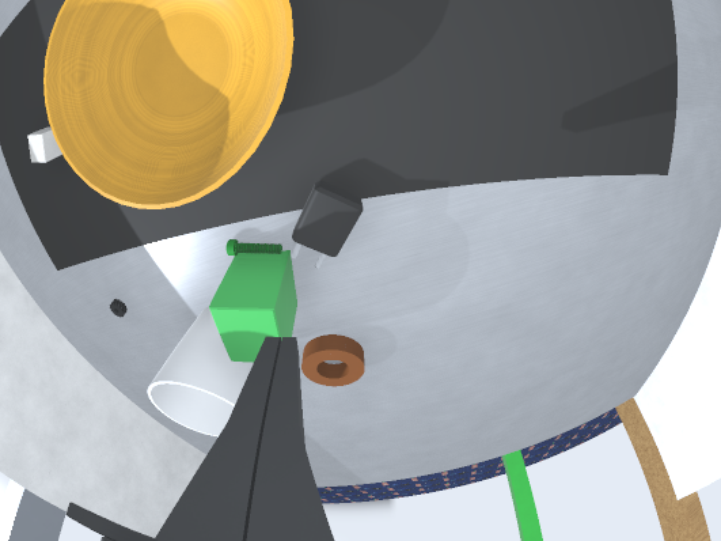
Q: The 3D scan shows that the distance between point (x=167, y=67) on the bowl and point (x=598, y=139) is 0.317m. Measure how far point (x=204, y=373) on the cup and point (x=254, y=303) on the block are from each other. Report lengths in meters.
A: 0.069m
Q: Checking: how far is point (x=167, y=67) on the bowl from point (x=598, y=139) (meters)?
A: 0.317m
